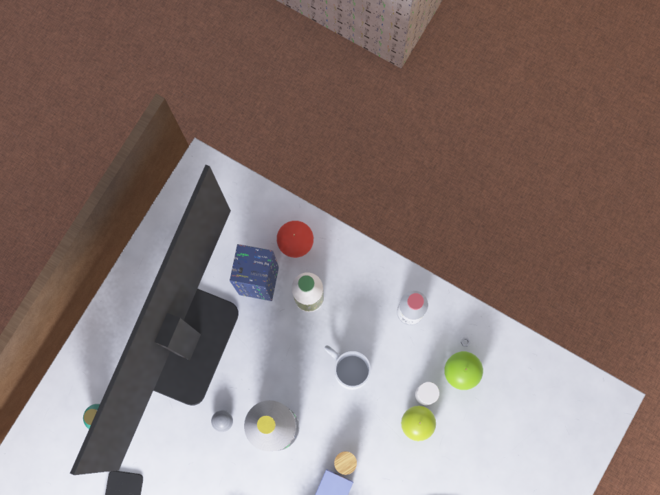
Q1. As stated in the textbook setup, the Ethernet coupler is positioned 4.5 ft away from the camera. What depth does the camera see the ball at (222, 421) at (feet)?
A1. About 6.6 ft

